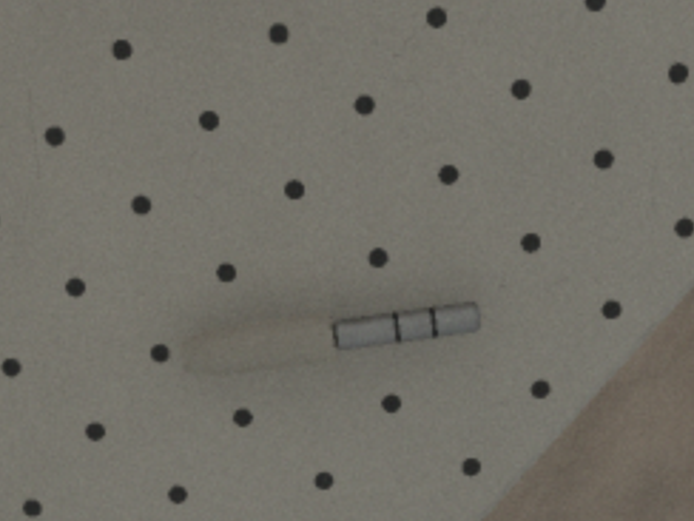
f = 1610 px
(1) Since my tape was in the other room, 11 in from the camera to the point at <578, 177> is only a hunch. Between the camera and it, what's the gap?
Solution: 12.9 in
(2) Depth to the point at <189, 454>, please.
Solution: 13.3 in
